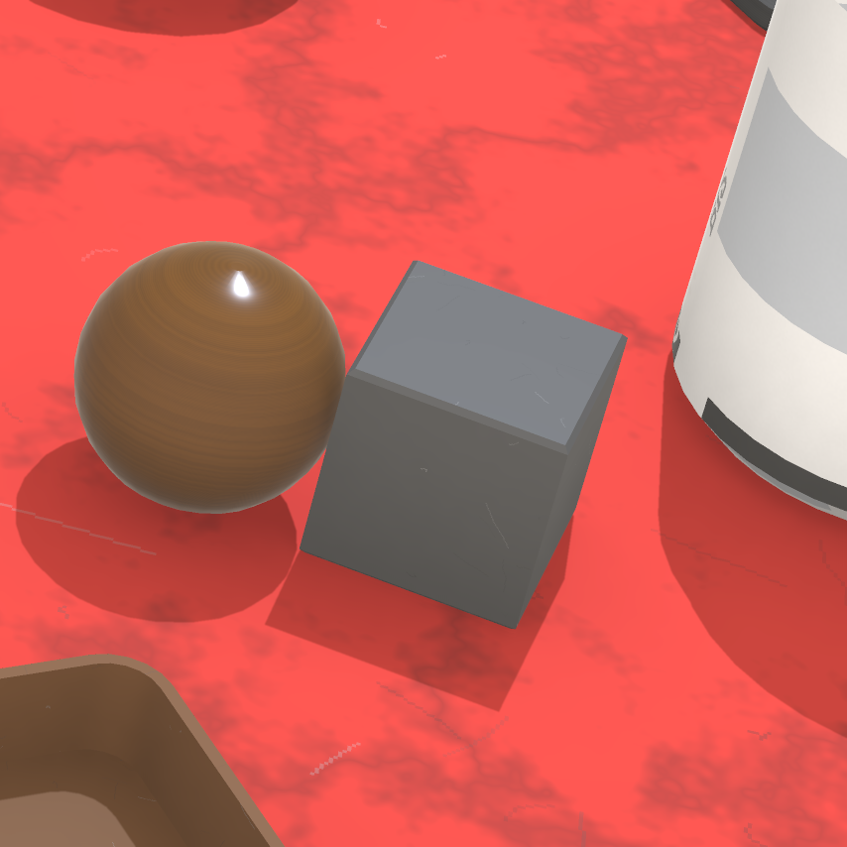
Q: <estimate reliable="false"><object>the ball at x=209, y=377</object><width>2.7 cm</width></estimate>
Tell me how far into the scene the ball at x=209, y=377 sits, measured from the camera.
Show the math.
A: Real size ~ 4.8 cm
Edge pixels: (79, 341), (336, 411)
Apparent size = sqrt((336 - 79)**2 + (411 - 341)**2) = 266 px
Focal length ~ 5780 px
Distance = focal length * real size / apparent size = 5780 * 4.8 / 266 = 104.3 cm
